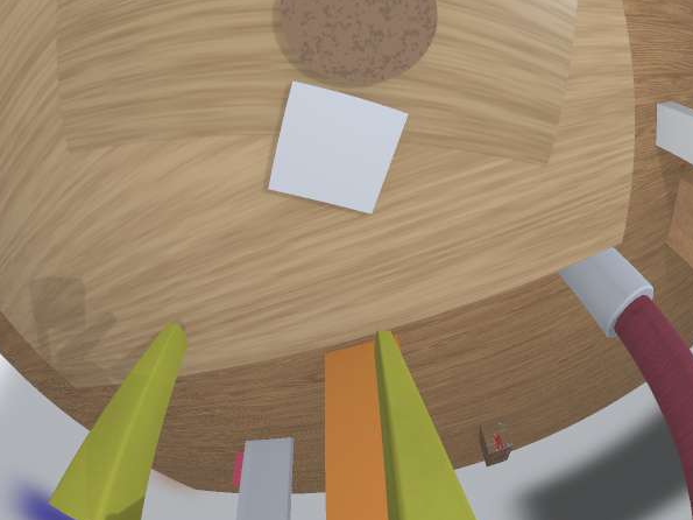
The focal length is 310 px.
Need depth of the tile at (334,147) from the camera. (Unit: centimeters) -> around 17cm
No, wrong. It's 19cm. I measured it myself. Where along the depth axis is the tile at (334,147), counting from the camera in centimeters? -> 19cm
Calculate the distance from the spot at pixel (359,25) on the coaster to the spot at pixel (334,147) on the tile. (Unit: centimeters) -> around 8cm
